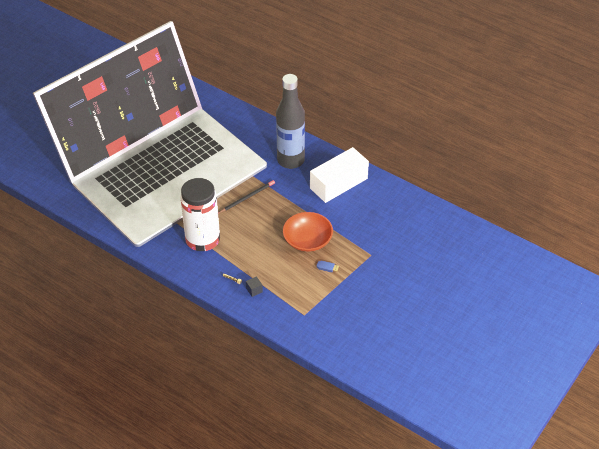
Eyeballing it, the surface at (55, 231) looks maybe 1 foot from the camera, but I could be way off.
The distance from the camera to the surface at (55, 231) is 10.3 feet.
